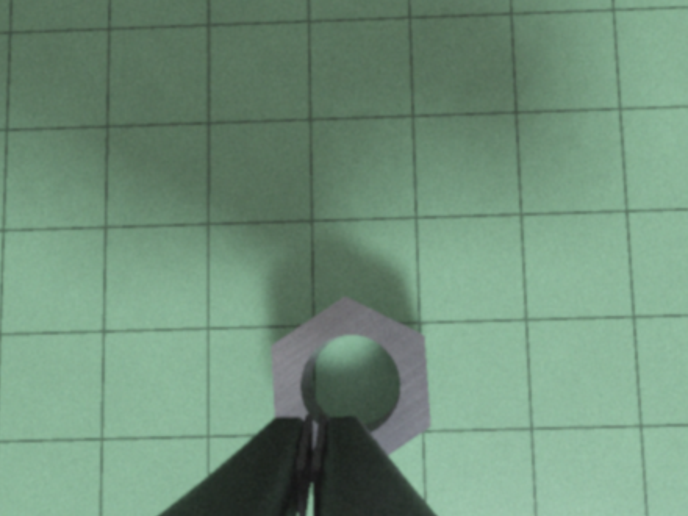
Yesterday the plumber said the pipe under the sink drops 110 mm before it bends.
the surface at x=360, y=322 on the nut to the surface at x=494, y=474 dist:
48 mm
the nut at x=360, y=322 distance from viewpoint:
143 mm
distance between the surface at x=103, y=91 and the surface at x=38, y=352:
64 mm
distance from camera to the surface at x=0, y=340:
167 mm
